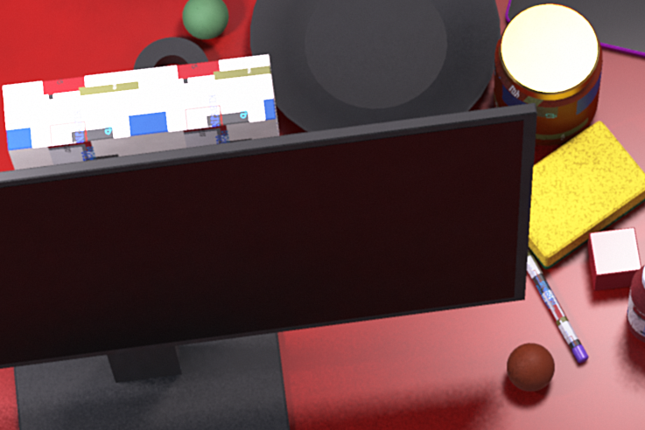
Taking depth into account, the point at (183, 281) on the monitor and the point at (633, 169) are 46cm apart.
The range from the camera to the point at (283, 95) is 270cm.
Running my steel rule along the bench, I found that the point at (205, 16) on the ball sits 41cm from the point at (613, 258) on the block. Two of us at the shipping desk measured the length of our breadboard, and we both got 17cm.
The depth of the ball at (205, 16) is 272cm.
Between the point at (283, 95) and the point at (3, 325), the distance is 39cm.
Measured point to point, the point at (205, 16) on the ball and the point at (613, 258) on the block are 41cm apart.
